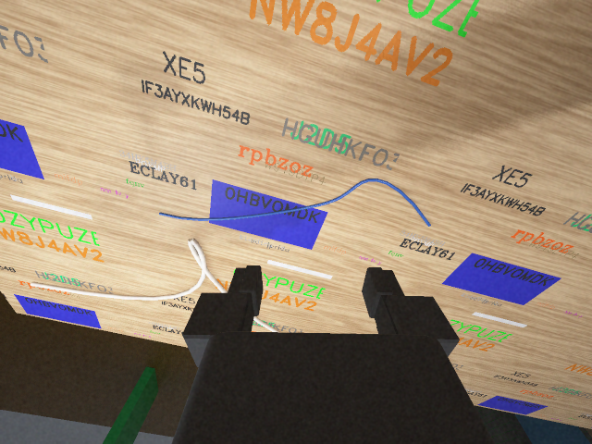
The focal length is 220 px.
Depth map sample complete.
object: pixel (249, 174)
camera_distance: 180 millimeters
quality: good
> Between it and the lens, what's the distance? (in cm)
18 centimeters
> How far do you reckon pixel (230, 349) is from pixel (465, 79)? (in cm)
19 centimeters
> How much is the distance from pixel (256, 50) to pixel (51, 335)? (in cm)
227.3 centimeters
